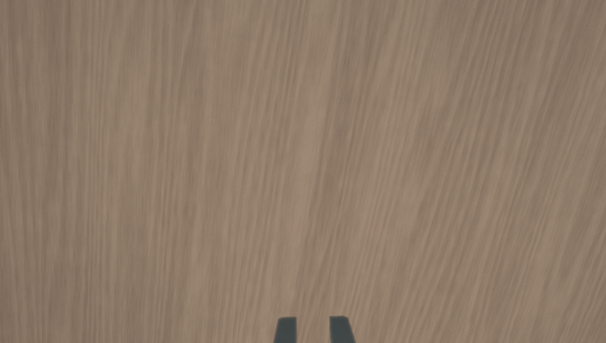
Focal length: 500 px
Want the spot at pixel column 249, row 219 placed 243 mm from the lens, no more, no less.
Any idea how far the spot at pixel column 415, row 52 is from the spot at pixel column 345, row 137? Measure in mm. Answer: around 49 mm
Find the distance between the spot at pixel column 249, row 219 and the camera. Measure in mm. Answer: around 246 mm
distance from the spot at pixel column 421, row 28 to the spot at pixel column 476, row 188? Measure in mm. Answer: around 83 mm
